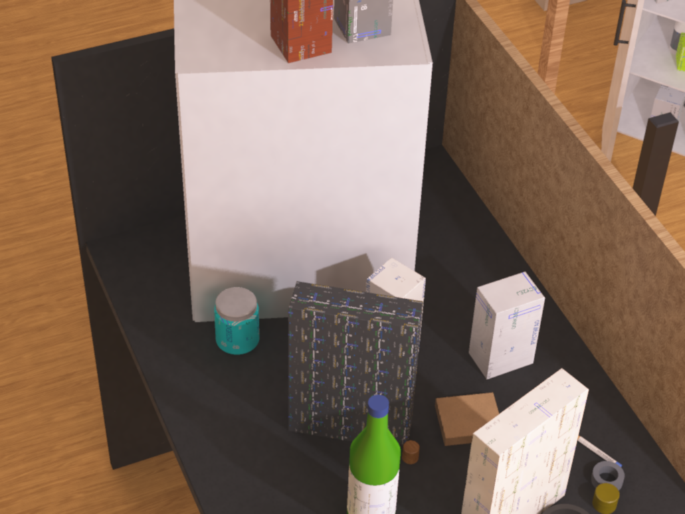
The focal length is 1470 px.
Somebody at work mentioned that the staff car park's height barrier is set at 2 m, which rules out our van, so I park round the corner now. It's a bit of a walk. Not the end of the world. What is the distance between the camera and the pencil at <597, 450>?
2.44 m.
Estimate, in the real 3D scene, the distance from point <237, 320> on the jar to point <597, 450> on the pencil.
0.64 m.
